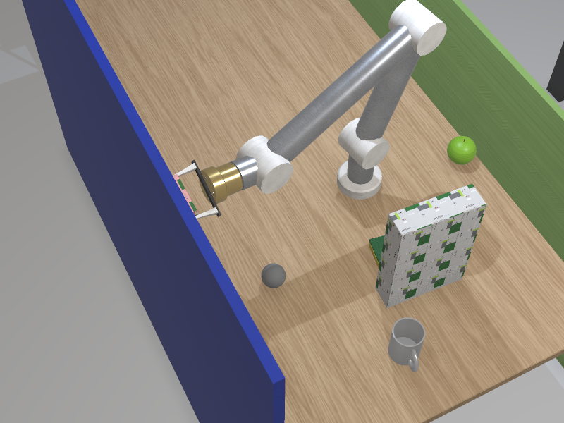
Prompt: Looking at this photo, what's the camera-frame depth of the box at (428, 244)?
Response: about 1.84 m

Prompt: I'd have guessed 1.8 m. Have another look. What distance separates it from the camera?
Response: about 1.84 m

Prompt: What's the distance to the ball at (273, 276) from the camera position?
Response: about 1.99 m

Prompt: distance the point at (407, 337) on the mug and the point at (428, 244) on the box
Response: about 0.24 m

